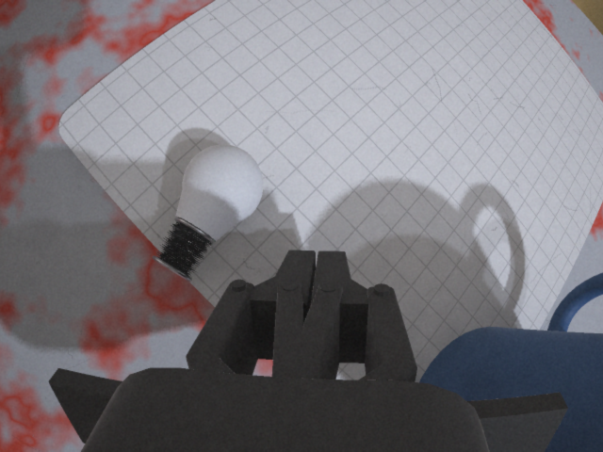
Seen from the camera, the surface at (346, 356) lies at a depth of 4.7 inches.
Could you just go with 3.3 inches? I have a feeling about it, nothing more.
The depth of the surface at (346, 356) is 4.7 inches.
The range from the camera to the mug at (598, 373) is 3.5 inches.
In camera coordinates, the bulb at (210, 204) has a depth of 5.2 inches.
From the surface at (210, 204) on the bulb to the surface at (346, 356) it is 2.6 inches.
